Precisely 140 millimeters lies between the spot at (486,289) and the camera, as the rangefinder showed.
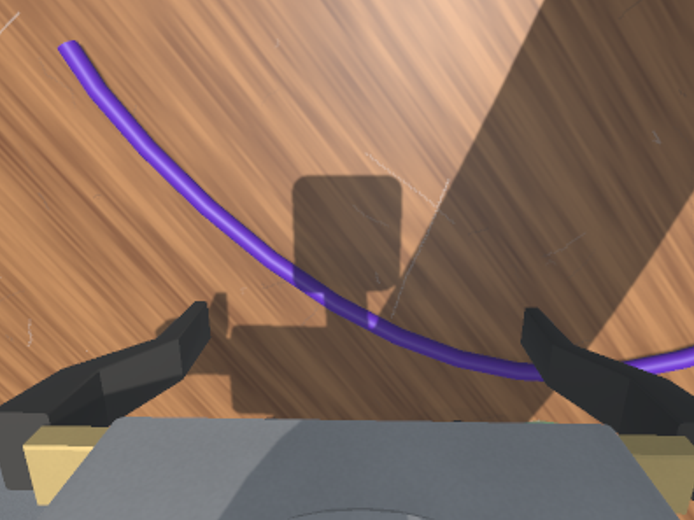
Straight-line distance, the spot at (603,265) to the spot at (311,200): 93 millimeters.
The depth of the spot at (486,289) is 140 millimeters.
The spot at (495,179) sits 128 millimeters from the camera.
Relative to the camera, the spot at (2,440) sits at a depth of 84 millimeters.
